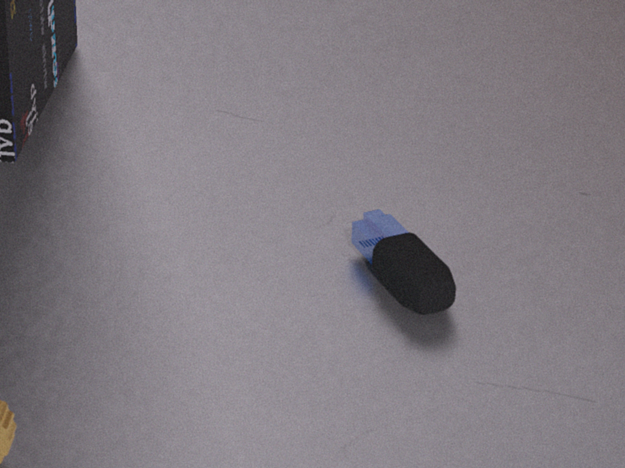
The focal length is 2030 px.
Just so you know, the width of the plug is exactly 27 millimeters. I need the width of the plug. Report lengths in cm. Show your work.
Physical size: about 2.7 cm (as stated)
No estimate is needed, so the answer is 2.7 cm.
